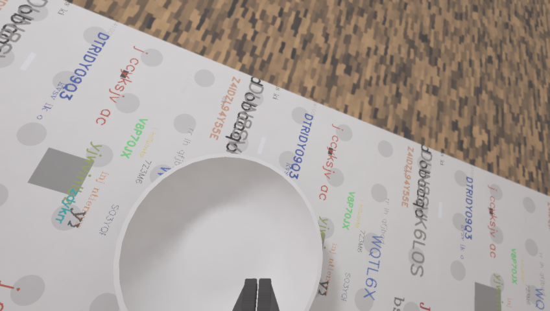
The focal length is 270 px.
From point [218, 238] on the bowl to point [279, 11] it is 126.9 cm.
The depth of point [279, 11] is 124.6 cm.
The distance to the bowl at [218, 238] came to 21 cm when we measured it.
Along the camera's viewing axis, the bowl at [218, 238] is 21 cm out.
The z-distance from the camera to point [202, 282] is 19.9 cm.
